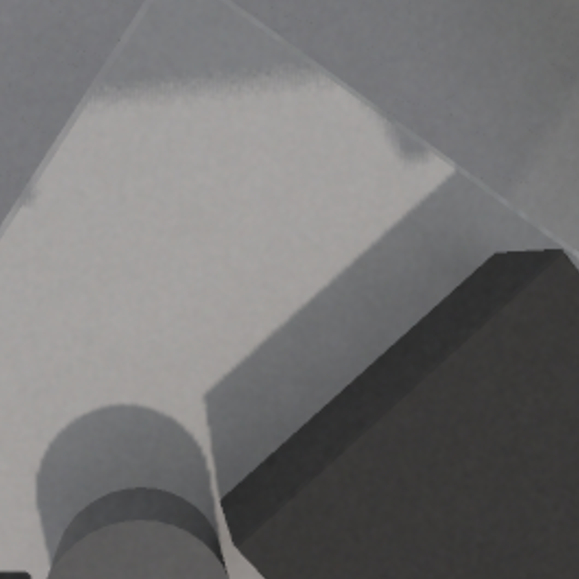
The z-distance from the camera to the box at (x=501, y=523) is 19 centimeters.
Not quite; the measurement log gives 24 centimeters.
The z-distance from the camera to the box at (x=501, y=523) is 24 centimeters.
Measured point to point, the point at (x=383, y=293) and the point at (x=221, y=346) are 5 centimeters apart.
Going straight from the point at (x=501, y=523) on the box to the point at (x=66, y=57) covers 122 centimeters.
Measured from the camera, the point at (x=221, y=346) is 28 centimeters away.
